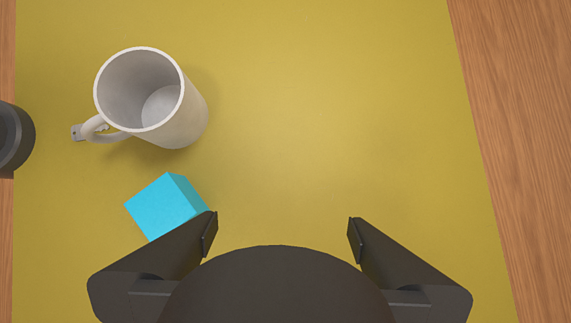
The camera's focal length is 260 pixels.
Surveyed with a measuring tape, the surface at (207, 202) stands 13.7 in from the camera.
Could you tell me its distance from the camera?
13.7 in
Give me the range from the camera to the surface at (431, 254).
13.6 in
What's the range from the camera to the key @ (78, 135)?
13.9 in
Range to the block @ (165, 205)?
11.4 in
